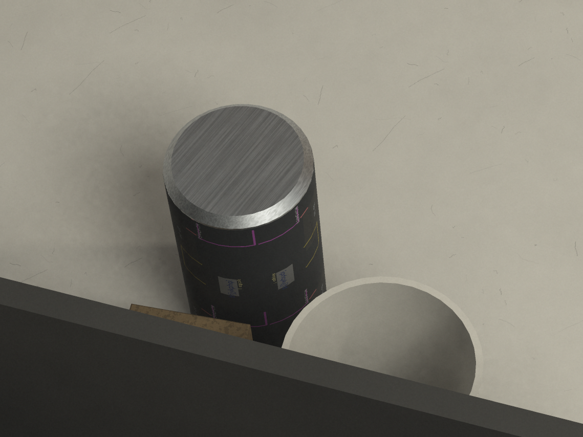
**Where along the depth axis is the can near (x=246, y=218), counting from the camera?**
919 mm

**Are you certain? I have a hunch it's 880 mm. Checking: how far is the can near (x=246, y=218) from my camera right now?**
919 mm

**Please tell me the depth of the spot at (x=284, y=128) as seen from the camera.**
942 mm

